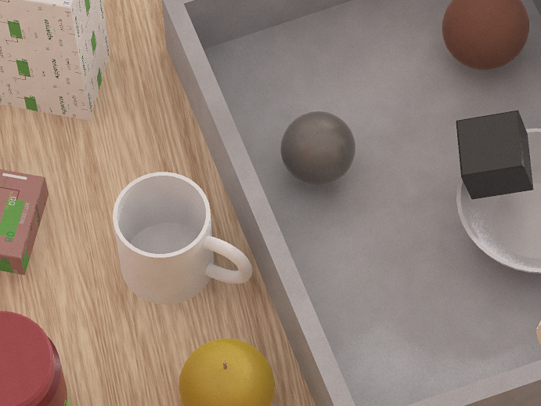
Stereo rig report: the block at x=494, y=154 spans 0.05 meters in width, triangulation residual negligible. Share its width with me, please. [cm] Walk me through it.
Actual span ≈ 5.0 cm (from the question)
So the width is 5.0 cm.
